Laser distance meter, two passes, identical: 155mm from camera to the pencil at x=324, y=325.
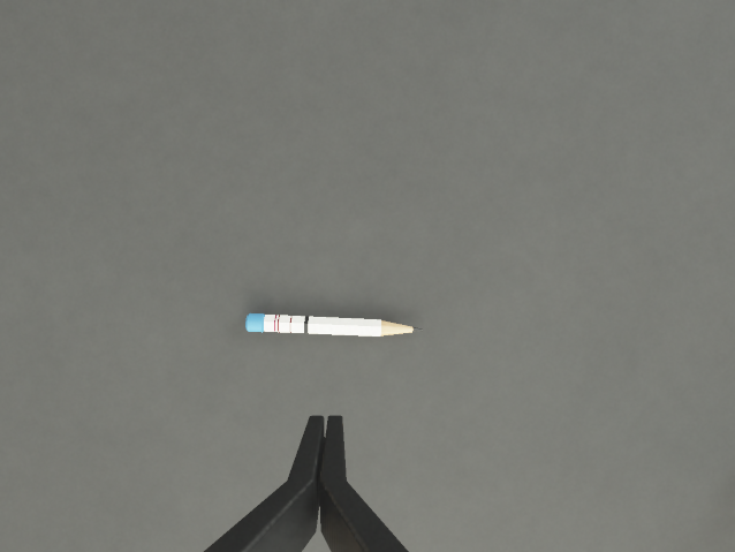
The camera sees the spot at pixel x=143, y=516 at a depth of 182mm.
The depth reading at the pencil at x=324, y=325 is 155mm.
